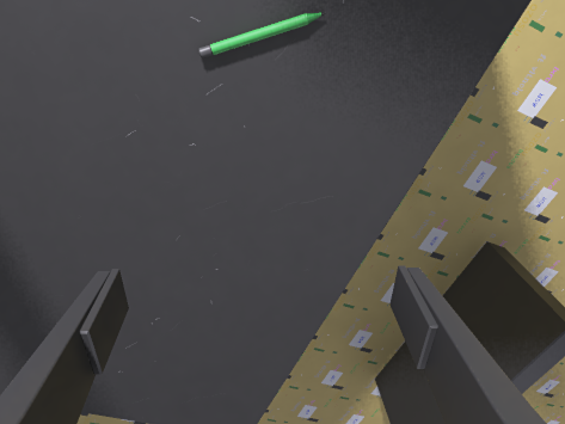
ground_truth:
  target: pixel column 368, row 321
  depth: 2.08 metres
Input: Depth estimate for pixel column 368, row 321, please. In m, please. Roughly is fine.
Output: 2.08 metres
